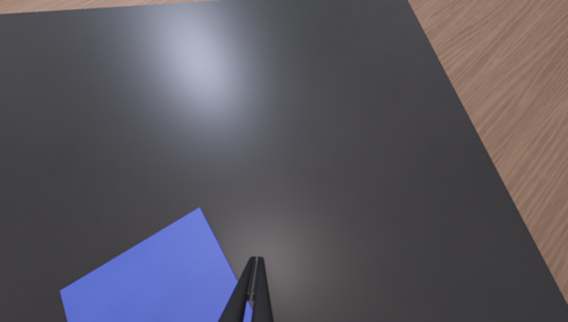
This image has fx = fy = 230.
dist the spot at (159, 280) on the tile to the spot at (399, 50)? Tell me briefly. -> Roughly 25.2 cm in a straight line.
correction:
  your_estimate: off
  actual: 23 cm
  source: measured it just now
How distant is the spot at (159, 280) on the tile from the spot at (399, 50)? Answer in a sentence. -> That's given as 23 cm.
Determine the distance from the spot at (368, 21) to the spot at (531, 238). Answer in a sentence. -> I get 19.2 cm.
